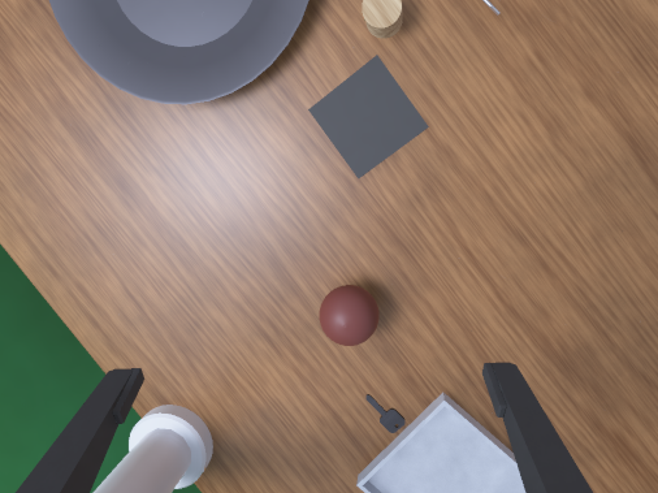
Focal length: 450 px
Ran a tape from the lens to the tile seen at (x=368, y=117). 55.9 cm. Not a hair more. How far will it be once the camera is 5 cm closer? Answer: 50.9 cm.
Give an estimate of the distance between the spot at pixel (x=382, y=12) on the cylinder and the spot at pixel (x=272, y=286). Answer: ~37.3 cm.
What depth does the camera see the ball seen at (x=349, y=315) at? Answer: ~54.2 cm.
